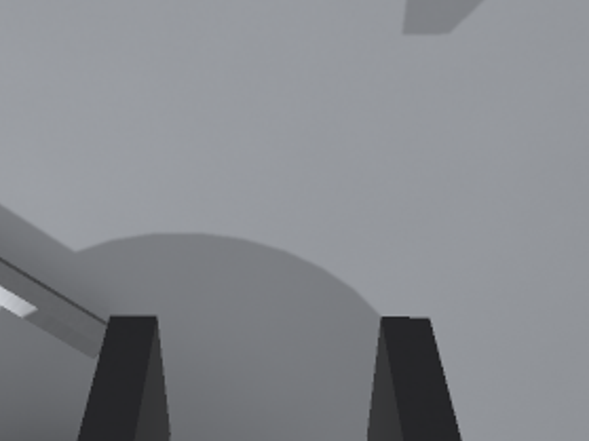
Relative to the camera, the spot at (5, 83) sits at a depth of 11.6 cm.
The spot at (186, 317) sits 14.4 cm from the camera.
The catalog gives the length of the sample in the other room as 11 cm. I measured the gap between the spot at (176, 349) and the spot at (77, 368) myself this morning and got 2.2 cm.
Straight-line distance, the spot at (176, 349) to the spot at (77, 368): 2.2 cm.
